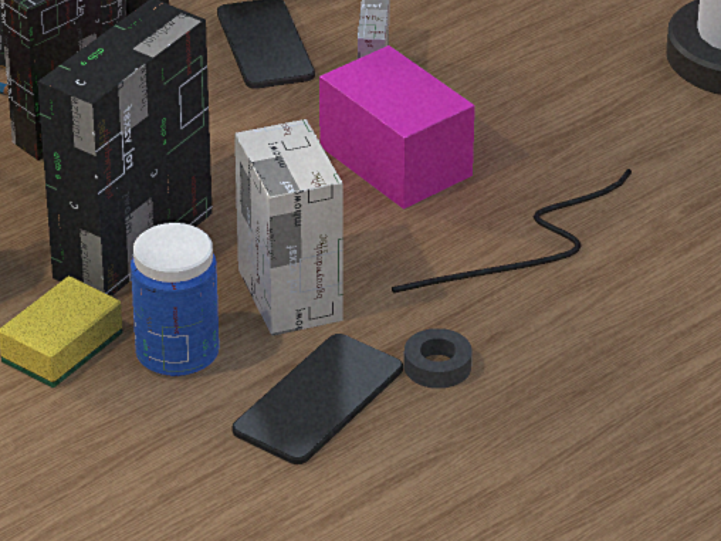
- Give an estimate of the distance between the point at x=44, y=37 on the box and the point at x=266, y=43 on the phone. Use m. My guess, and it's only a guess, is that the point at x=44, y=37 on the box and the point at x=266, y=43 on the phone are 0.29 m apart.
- Roughly 0.3 m.
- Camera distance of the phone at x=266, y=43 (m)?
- Estimated at 3.04 m.
